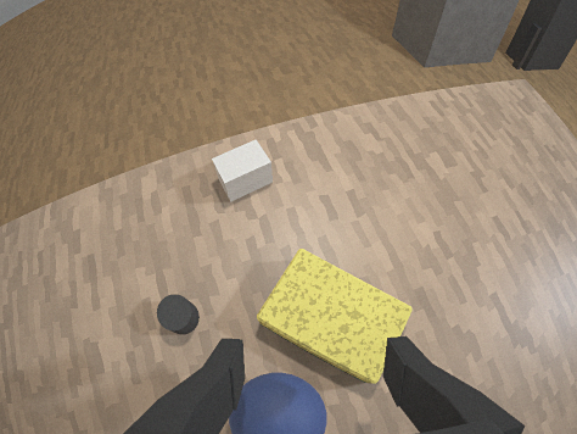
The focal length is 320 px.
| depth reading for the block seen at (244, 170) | 284 millimetres |
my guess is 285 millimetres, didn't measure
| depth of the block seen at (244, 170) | 284 millimetres |
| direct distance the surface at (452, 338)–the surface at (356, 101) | 1330 millimetres |
